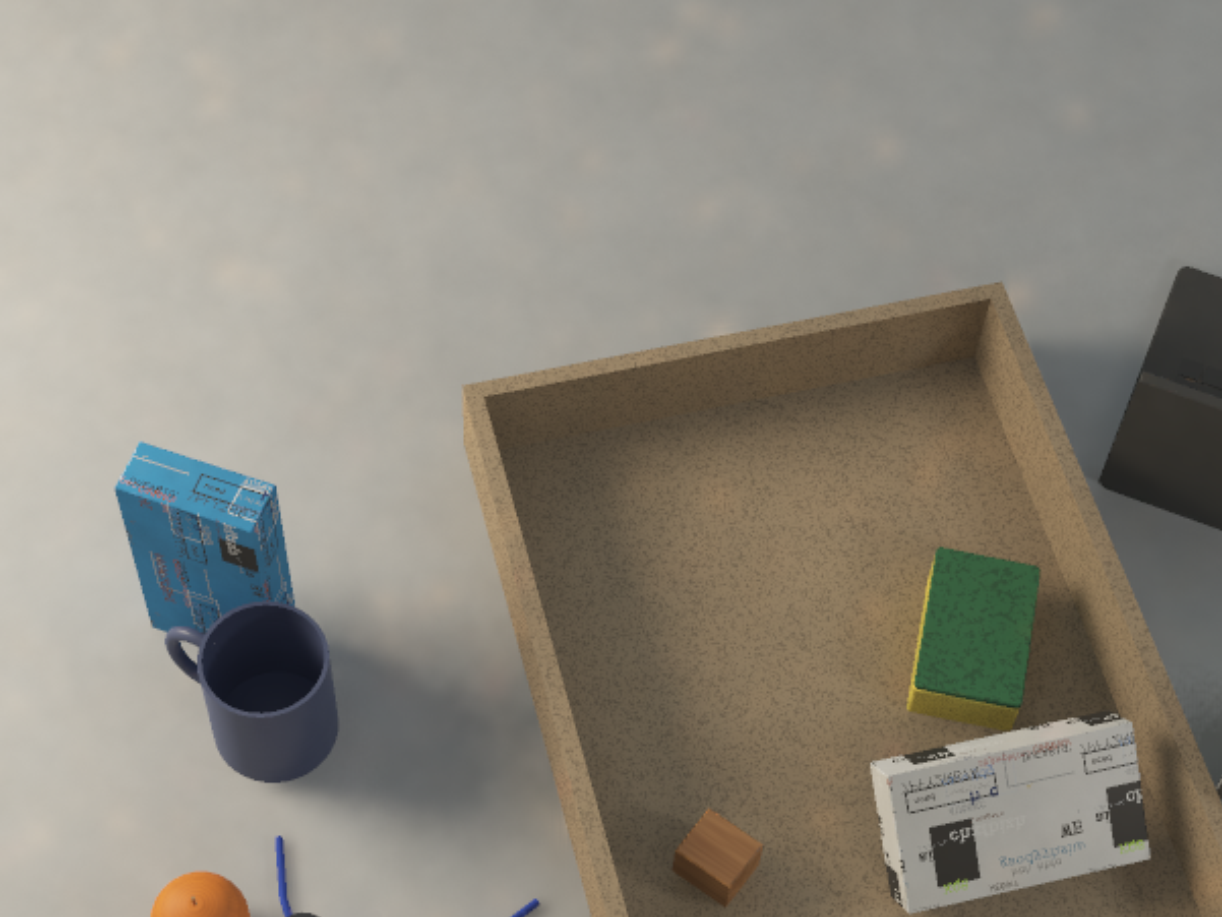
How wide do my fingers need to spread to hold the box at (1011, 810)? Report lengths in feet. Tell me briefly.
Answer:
The physical width of the box at (1011, 810) comes out to 0.3 ft.
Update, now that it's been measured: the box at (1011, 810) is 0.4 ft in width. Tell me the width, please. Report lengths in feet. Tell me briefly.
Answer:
The physical width of the box at (1011, 810) comes out to 0.4 ft.
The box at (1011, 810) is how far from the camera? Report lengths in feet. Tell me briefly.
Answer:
The distance between the lens and the box at (1011, 810) is 6.1 ft.
